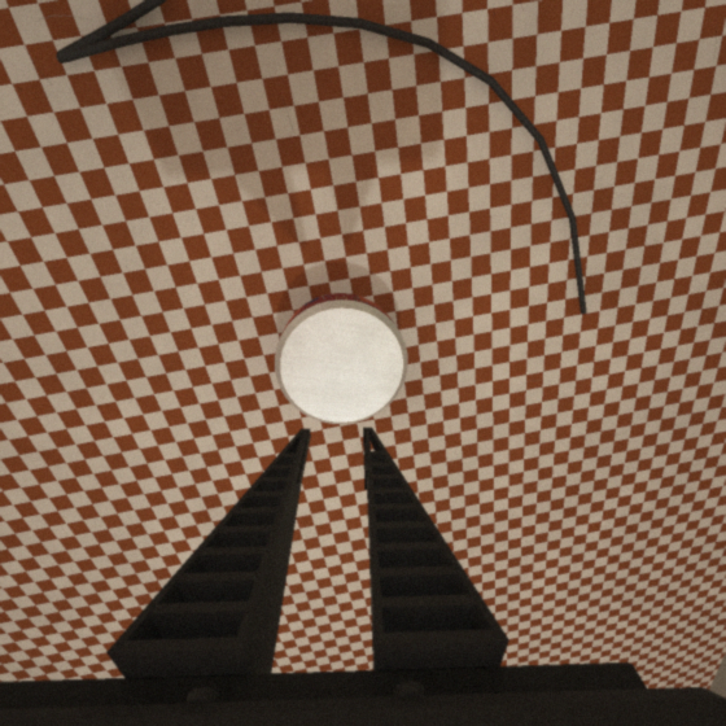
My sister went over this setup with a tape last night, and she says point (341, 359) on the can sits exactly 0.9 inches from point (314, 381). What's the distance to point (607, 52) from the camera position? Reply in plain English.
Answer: The depth is 7.4 inches.
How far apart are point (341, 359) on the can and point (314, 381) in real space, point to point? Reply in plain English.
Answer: Using the given value, 0.9 inches.
